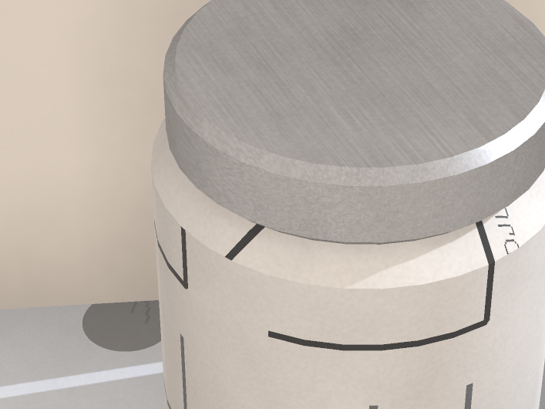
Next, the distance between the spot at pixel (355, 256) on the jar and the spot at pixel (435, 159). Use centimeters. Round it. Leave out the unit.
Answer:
2
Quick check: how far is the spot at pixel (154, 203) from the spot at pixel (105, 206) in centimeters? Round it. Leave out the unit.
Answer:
7
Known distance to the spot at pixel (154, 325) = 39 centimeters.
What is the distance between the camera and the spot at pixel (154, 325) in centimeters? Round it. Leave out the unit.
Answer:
39
